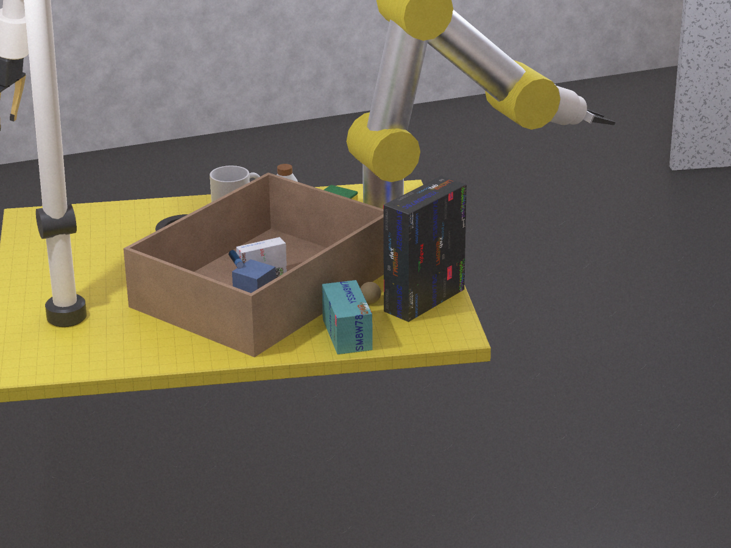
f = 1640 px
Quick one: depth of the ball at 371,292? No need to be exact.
I'd say 295 cm.
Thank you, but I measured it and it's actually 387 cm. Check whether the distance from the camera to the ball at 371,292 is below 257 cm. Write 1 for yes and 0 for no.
0
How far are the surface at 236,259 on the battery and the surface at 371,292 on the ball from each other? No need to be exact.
33 cm
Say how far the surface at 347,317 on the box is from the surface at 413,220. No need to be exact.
It comes to 27 cm.
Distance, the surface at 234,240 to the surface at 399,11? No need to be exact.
Straight line: 71 cm.
